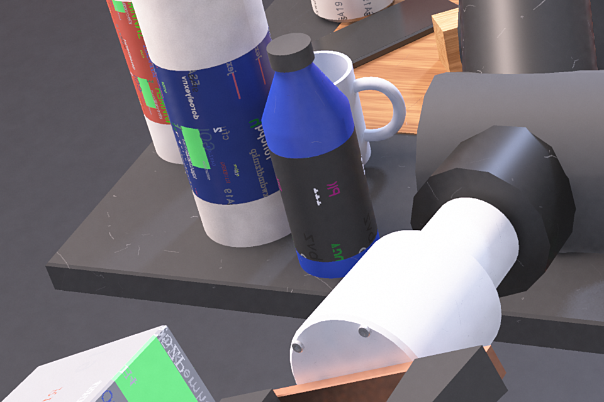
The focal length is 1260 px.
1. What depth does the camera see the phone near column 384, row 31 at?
118.1 centimetres
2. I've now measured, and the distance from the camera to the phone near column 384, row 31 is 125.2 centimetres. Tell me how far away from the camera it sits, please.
125.2 centimetres
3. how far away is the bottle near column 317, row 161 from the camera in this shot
89.9 centimetres
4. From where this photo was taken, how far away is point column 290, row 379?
237.2 centimetres
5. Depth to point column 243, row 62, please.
93.1 centimetres
